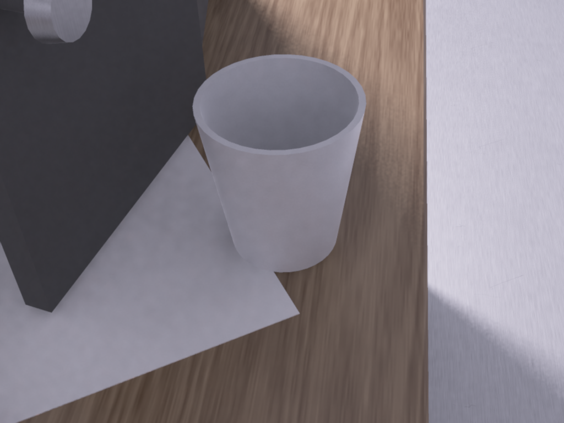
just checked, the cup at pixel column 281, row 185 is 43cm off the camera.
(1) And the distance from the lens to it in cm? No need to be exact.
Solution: 43cm
